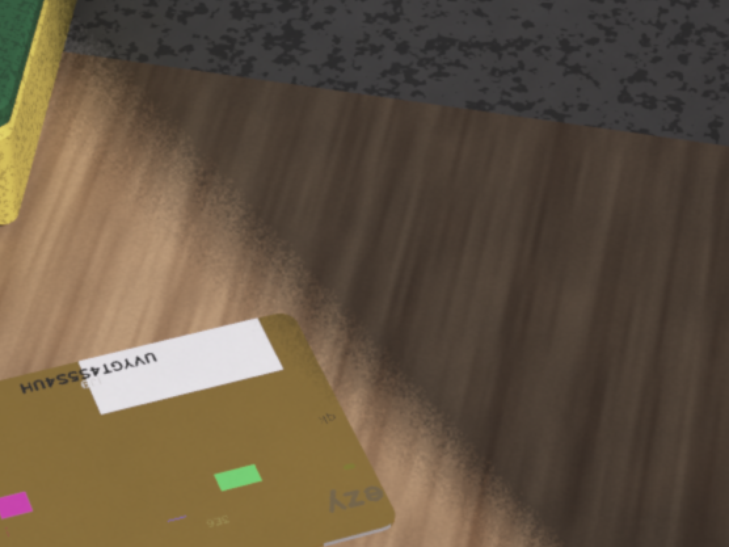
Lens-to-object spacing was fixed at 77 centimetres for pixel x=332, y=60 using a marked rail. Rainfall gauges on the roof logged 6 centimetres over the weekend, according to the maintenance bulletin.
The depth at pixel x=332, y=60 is 77 centimetres.
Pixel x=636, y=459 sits 66 centimetres from the camera.
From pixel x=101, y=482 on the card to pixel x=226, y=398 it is 4 centimetres.
